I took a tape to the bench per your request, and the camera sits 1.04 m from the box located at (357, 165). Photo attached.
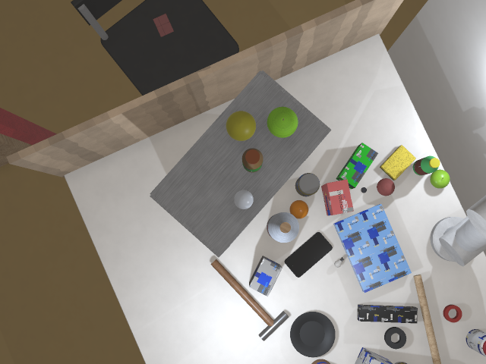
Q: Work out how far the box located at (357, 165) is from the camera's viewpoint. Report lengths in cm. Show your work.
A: Depth: about 104.0 cm (given)
No estimate is needed, so the answer is 104.0 cm.
